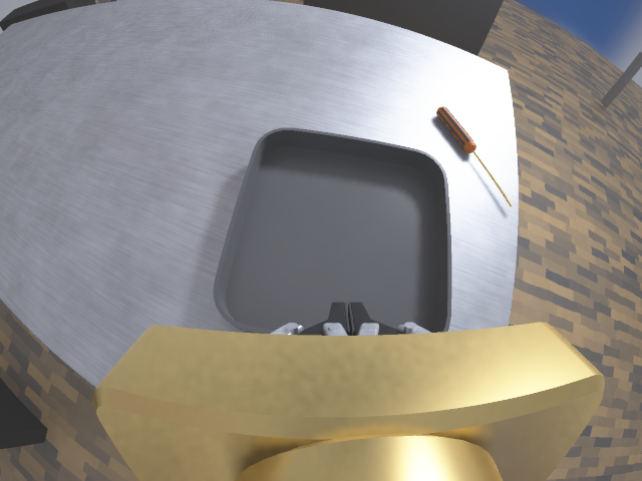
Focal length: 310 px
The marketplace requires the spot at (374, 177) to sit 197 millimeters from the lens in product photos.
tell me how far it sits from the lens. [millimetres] The depth is 308 millimeters.
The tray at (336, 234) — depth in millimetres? Depth: 281 millimeters.
